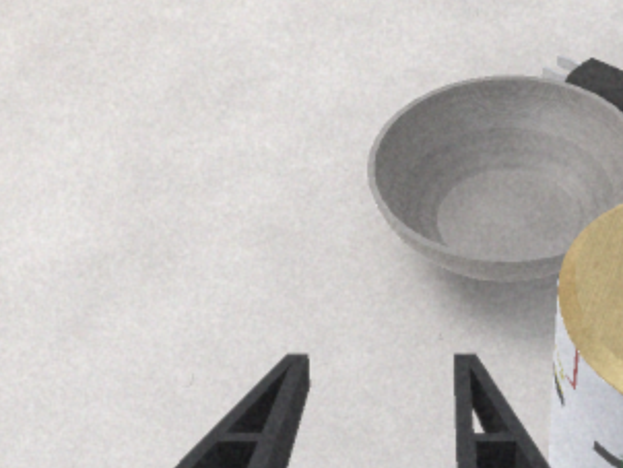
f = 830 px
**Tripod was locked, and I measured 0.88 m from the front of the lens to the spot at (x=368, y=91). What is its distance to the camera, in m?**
0.88 m

